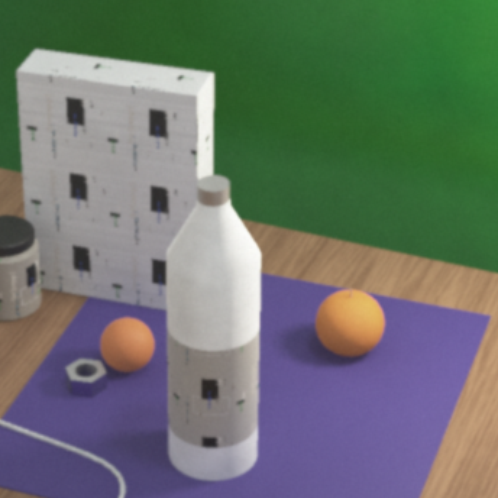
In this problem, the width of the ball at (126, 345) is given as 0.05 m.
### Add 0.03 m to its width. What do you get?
0.08 m.

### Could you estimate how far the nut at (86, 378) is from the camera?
Approx. 1.81 m.

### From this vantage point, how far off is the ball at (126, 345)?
Approx. 1.81 m.

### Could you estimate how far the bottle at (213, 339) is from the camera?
Approx. 1.62 m.

